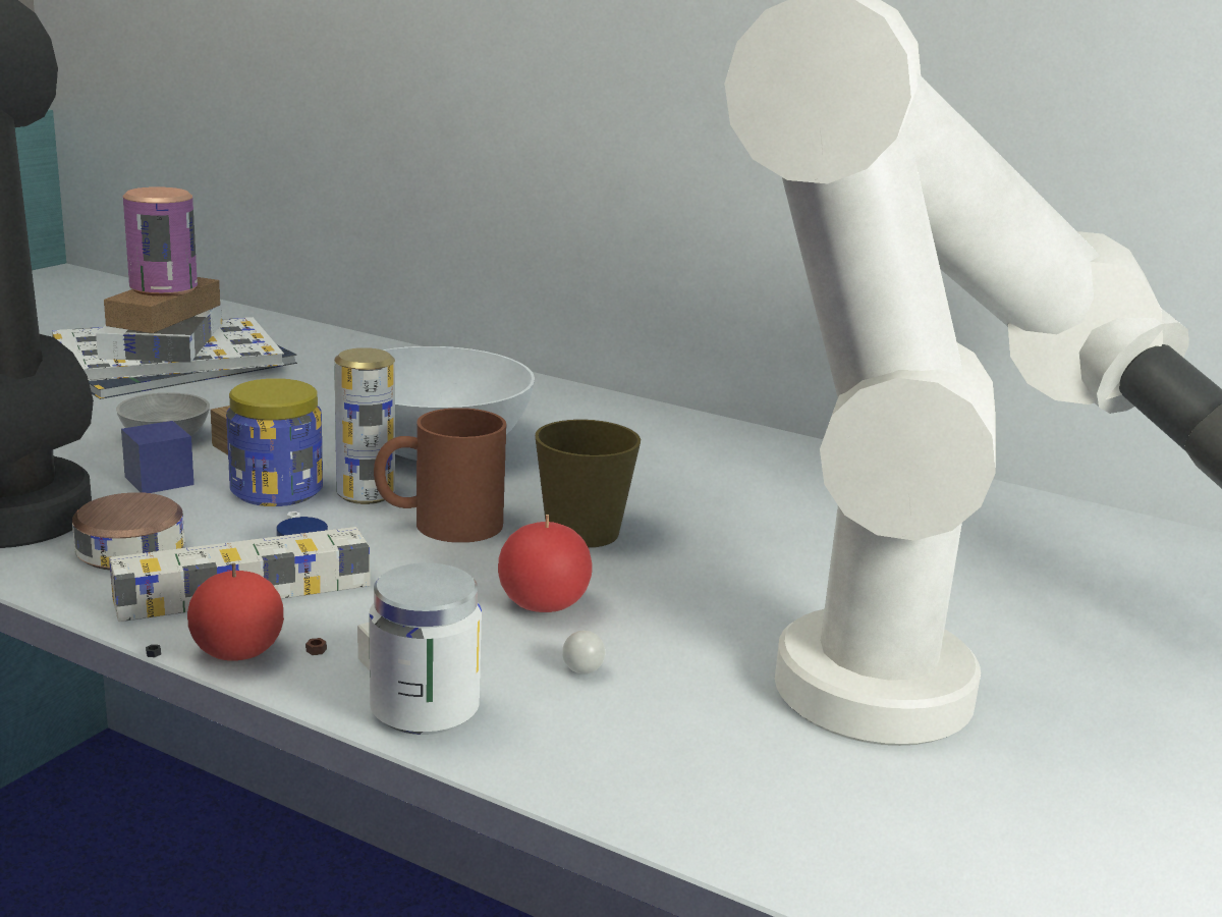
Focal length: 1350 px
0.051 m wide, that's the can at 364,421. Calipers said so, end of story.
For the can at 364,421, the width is 0.051 m.
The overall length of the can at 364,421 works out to 0.138 m.
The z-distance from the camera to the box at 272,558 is 1.014 m.
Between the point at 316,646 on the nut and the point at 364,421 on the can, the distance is 0.276 m.
